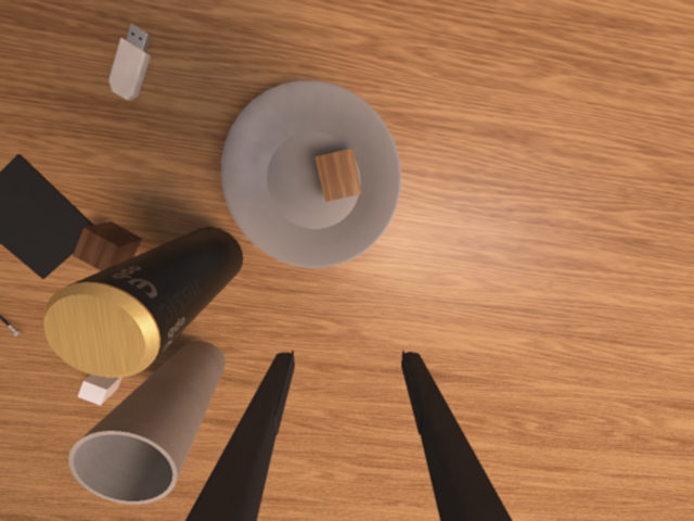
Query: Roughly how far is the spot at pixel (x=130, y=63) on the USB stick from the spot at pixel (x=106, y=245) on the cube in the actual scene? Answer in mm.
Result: Close to 139 millimetres.
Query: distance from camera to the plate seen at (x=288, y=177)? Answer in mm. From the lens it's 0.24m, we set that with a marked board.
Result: Based on your figure, 240 millimetres.
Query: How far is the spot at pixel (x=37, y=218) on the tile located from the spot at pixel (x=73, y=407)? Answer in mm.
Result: Straight line: 222 millimetres.
